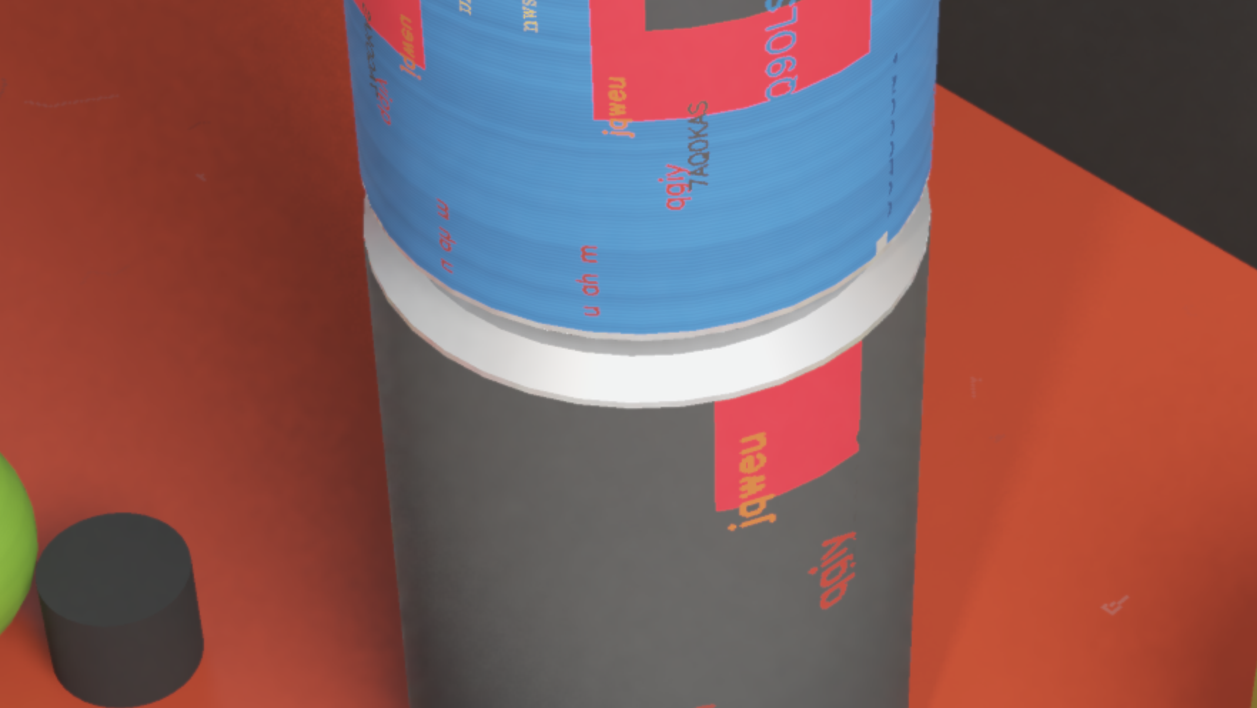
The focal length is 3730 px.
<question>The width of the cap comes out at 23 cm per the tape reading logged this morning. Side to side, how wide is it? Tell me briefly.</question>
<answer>About 23 mm, going by the photo. Is 23 cm a typo?</answer>
